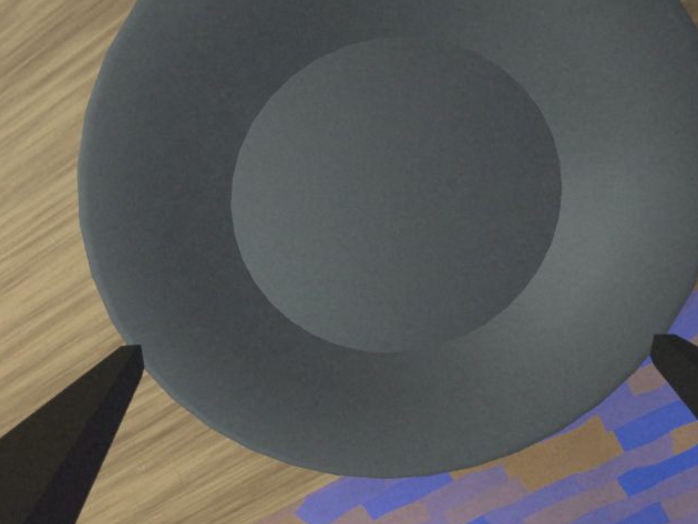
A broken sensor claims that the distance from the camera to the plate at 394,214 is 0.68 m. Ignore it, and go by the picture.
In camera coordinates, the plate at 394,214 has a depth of 0.197 m.
